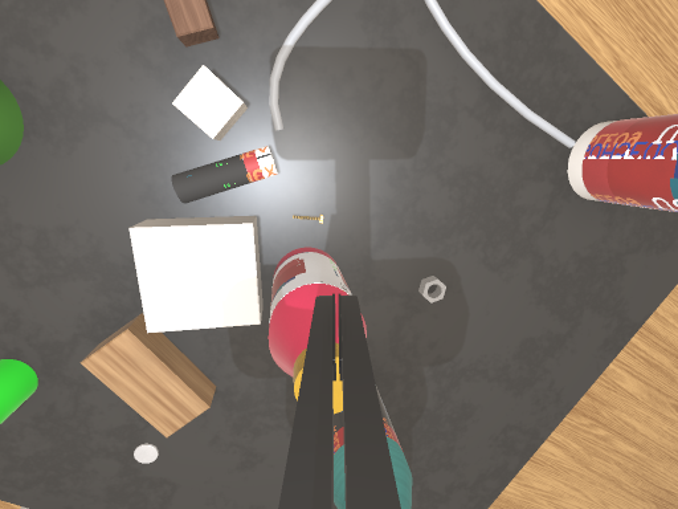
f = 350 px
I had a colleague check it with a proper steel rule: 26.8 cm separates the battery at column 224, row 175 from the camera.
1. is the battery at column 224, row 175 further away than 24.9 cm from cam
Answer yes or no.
yes
